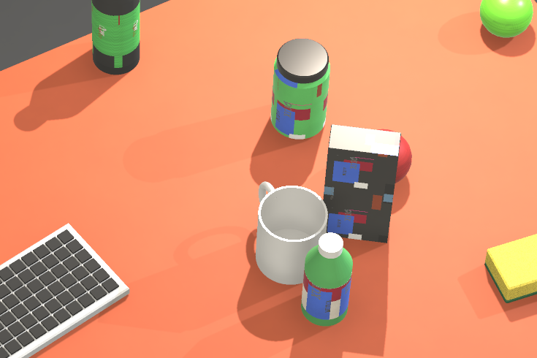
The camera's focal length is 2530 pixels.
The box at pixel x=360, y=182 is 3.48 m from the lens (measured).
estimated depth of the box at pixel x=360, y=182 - 3.48 m
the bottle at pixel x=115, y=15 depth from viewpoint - 3.67 m
